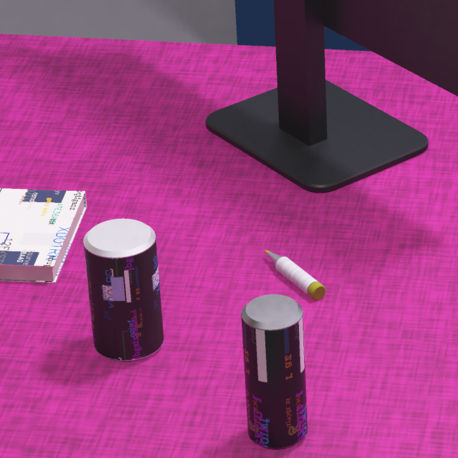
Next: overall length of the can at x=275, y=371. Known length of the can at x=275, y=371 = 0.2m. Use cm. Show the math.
Real size ≈ 20.0 cm (your figure)
There's nothing to calculate: the length is 20.0 cm.
